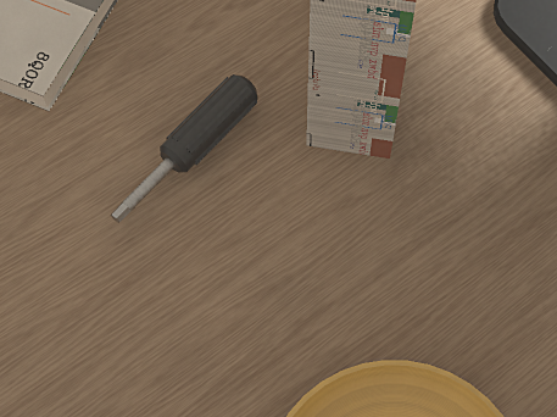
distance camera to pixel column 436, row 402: 27 inches
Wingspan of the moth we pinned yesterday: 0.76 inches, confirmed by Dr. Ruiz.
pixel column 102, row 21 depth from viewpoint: 31 inches
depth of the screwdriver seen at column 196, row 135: 29 inches
